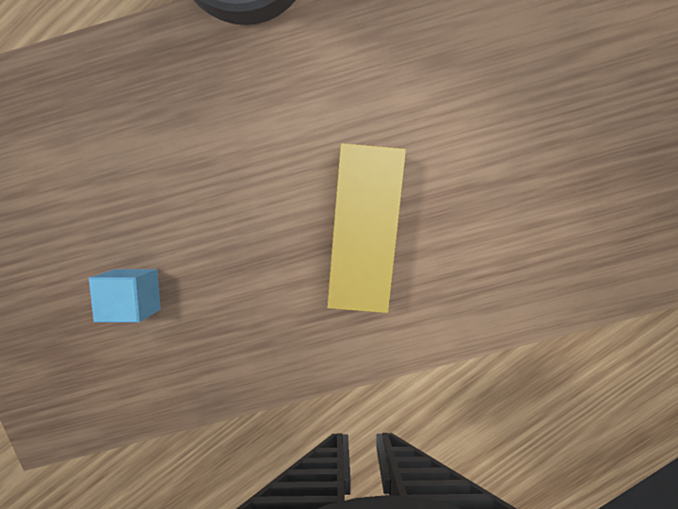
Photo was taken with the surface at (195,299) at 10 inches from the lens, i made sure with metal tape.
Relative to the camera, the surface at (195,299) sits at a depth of 10 inches.
